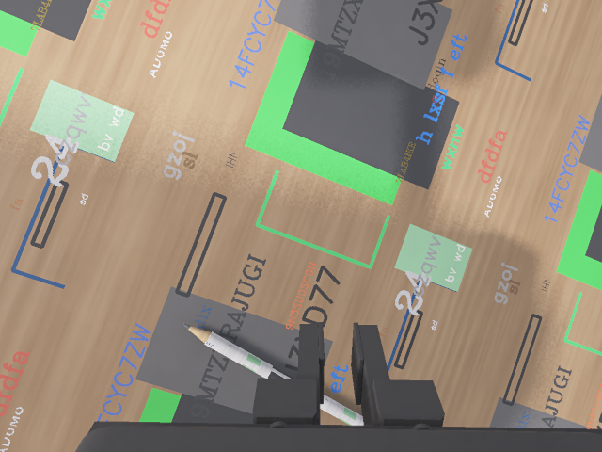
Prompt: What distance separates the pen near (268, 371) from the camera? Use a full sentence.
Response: The range from the camera to the pen near (268, 371) is 22.5 centimetres.

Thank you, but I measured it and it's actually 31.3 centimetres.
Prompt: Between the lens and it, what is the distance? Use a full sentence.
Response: Relative to the camera, the pen near (268, 371) sits at a depth of 31.3 centimetres.

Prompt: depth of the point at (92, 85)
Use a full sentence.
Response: The range from the camera to the point at (92, 85) is 30 centimetres.

